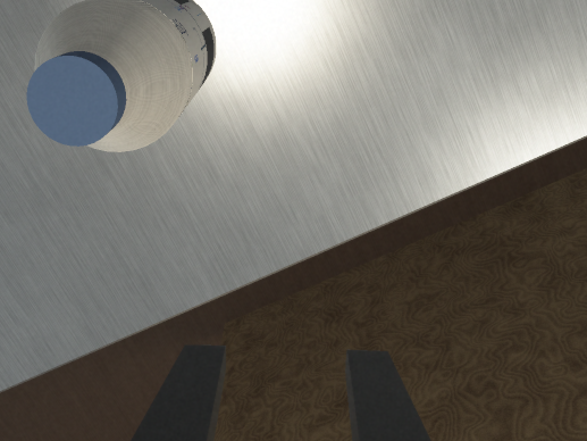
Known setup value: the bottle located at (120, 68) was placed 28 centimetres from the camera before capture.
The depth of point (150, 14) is 30.7 centimetres.
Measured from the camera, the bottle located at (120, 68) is 28 centimetres away.
